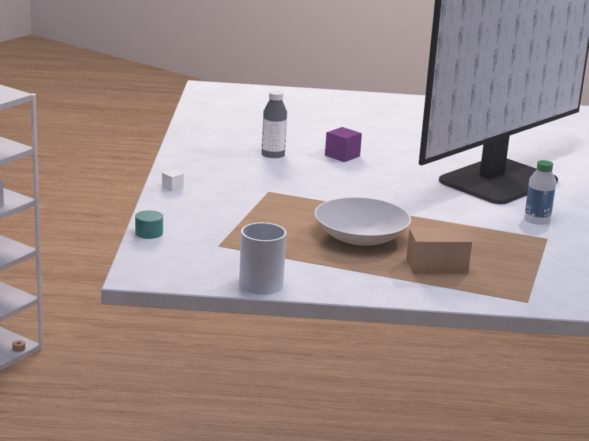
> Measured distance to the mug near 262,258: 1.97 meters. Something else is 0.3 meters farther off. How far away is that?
2.27 meters
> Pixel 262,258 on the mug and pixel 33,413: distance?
approximately 1.27 meters
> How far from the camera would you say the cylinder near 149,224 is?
approximately 2.16 meters
